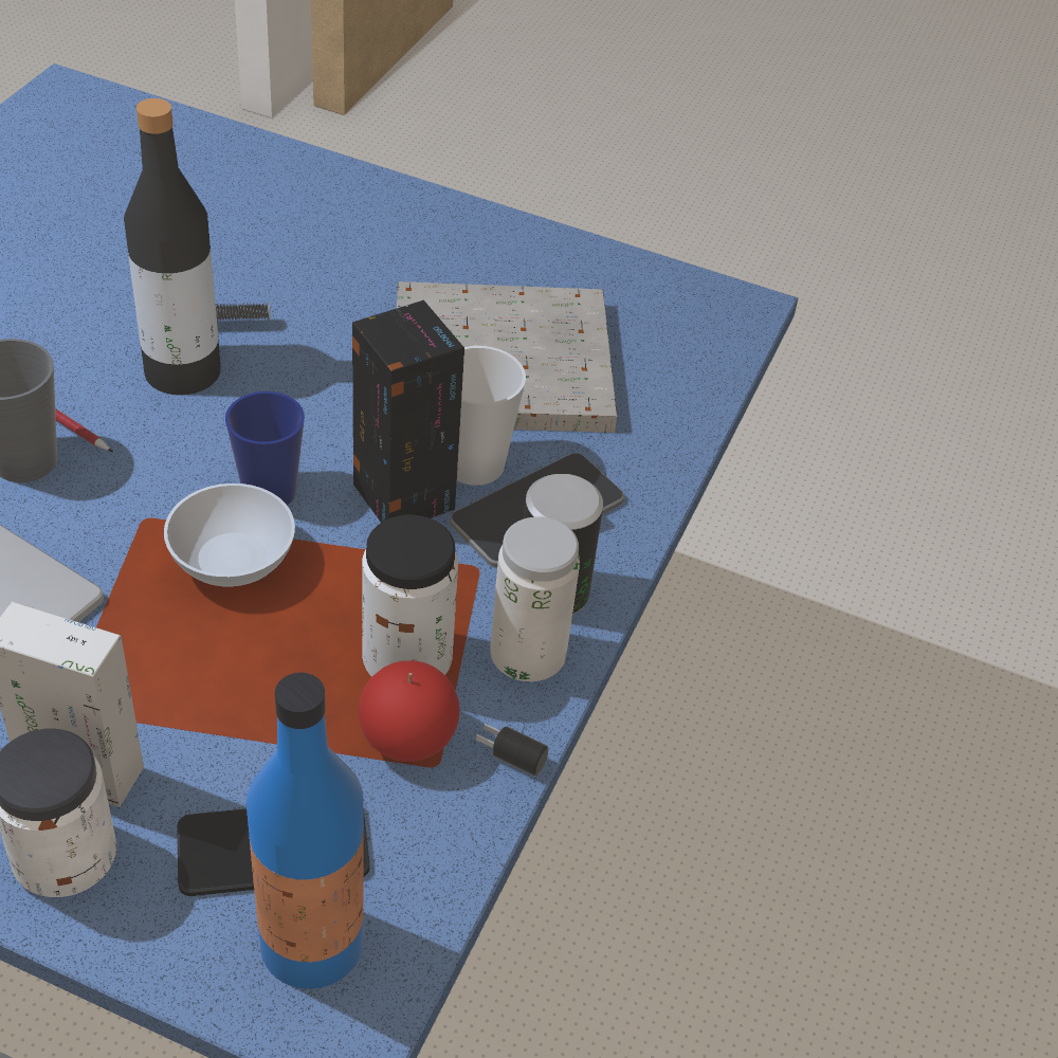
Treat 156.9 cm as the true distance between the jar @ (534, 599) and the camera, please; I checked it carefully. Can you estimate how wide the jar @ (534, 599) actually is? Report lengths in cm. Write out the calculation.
Depth = 156.9 cm (from the question)
Edges: (495, 594), (574, 603)
Size in the image = √((574 - 495)² + (603 - 594)²) = 80 px
Focal length ≈ 1570 px
Physical size = depth × size in the image / focal length = 156.9 × 80 / 1570 = 8.0 cm
